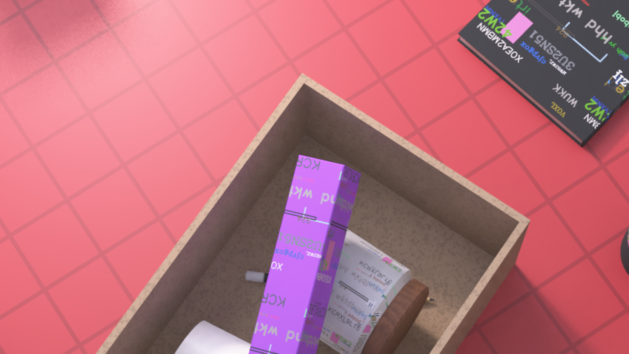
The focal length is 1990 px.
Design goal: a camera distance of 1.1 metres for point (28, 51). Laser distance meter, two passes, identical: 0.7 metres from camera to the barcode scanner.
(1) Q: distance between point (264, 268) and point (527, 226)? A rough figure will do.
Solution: 0.2 metres
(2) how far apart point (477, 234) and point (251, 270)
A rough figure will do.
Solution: 0.2 metres
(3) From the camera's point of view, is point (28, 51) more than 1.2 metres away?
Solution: Yes
